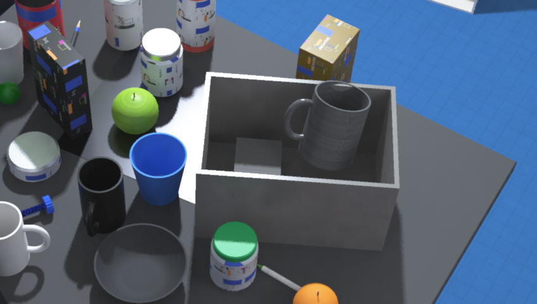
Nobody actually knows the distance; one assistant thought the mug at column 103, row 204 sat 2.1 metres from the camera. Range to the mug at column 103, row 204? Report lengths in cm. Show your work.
True span ≈ 6.8 cm
Opposite edges: (80, 198), (124, 192)
Span in pixels = sqrt((124 - 80)^2 + (198 - 192)^2) = 44 px
Focal length ≈ 1040 px
Depth = focal length * true span / span in pixels = 1040 * 6.8 / 44 = 160.7 cm
